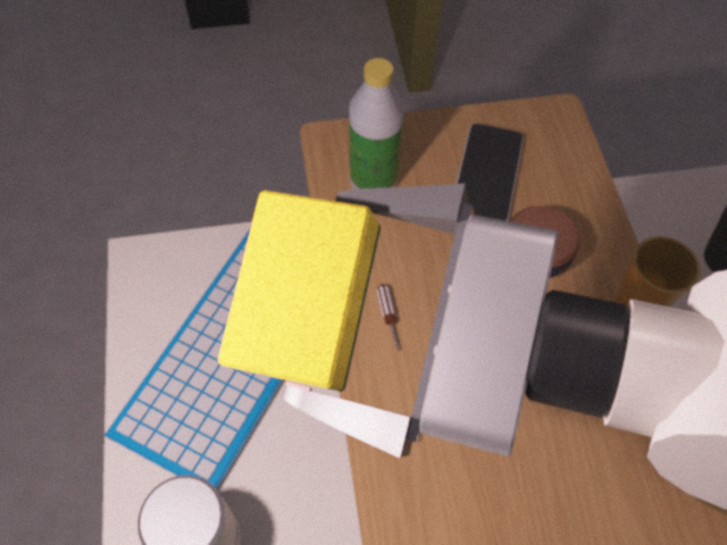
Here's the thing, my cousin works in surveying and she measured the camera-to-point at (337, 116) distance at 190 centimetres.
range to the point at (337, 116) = 190 centimetres.
